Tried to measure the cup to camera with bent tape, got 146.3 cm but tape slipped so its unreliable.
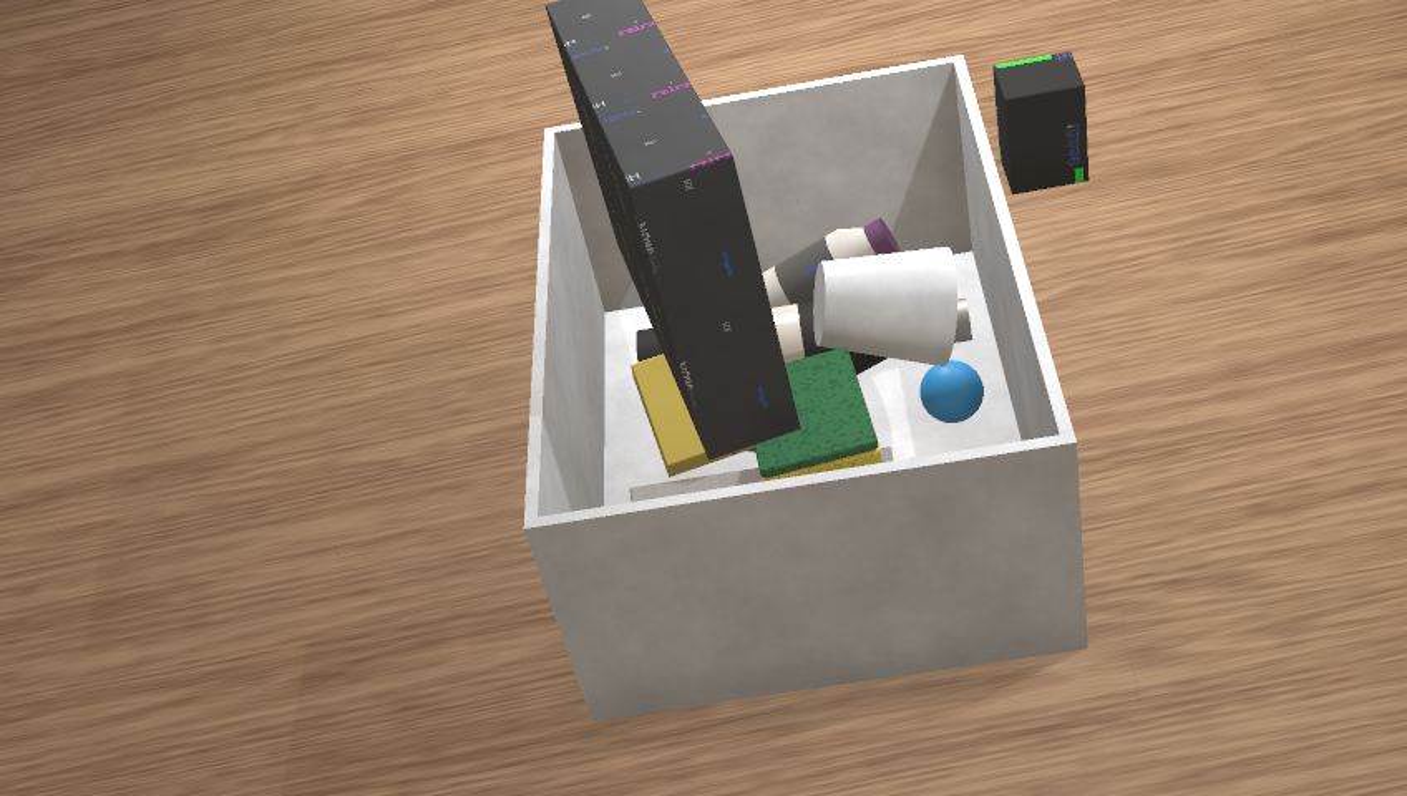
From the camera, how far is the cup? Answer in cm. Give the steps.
Real size: about 8.8 cm
Endpoints: (813, 306), (956, 306)
Apparent size = 956 - 813 = 143 px
Focal length: about 1760 px
Distance from the camera = focal length * real size / apparent size = 1760 * 8.8 / 143 = 108.3 cm
